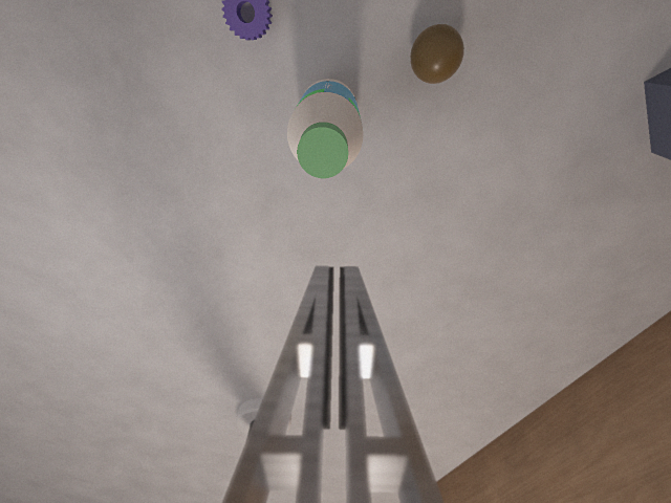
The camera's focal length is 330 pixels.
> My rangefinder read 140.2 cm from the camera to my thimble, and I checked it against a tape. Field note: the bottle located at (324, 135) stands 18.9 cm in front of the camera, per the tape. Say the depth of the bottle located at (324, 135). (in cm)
The range from the camera to the bottle located at (324, 135) is 18.9 cm.
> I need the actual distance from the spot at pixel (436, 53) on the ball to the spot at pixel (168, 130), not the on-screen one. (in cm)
From the spot at pixel (436, 53) on the ball to the spot at pixel (168, 130) it is 24.1 cm.
